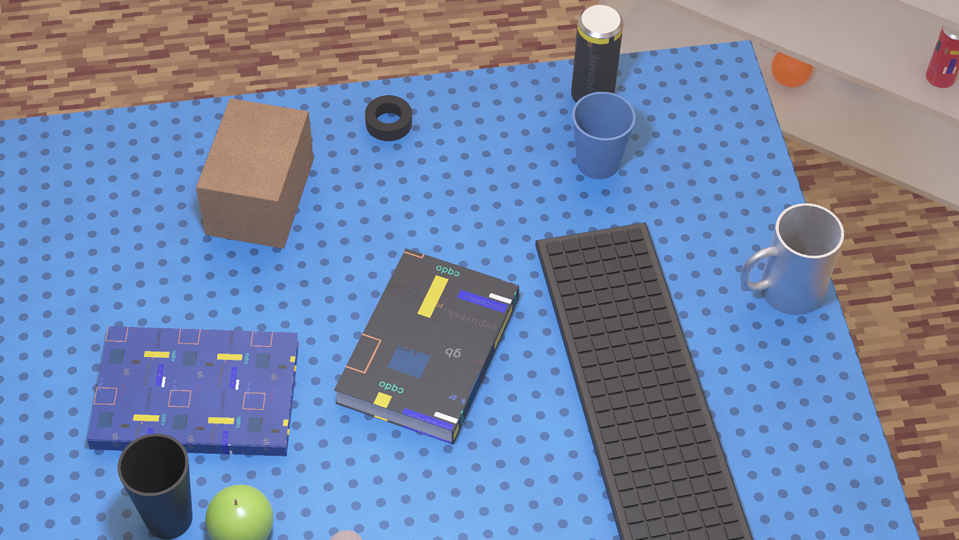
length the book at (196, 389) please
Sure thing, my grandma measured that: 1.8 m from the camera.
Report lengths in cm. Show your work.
Depth = 180.0 cm (given)
Edge pixels: (96, 387), (293, 394)
Span in pixels = √((293 - 96)² + (394 - 387)²) = 197 px
Focal length ≈ 1670 px
Real span = depth × span in pixels / focal length = 180.0 × 197 / 1670 = 21.2 cm
